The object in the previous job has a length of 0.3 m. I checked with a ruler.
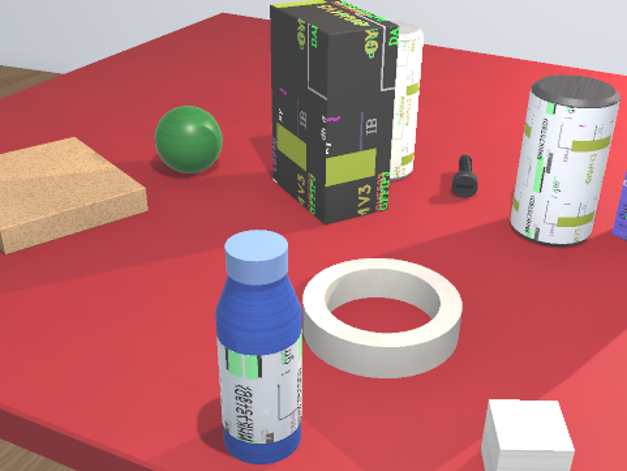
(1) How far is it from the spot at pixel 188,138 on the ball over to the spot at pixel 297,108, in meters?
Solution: Approx. 0.111 m
